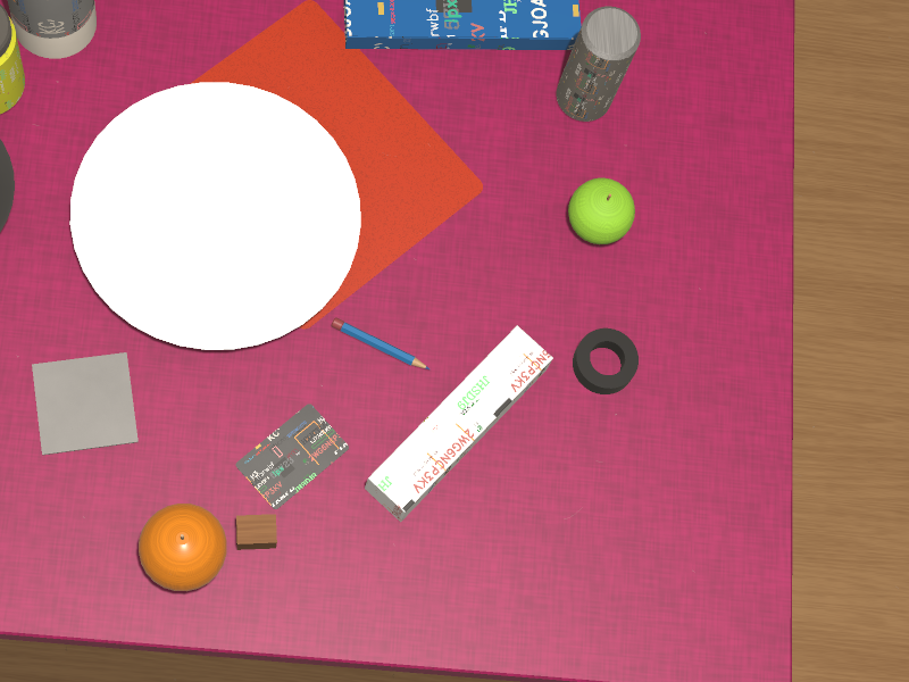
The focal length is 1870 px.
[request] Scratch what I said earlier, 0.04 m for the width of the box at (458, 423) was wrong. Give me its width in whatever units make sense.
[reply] 0.05 m.
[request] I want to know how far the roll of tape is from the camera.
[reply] 1.67 m.
